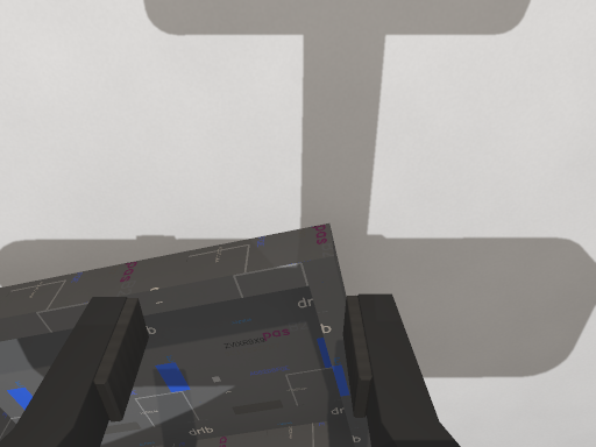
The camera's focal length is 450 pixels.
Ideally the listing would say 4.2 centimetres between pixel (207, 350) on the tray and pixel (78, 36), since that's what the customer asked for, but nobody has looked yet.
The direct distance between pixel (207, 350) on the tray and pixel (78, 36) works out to 9.1 centimetres.
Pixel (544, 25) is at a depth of 9 centimetres.
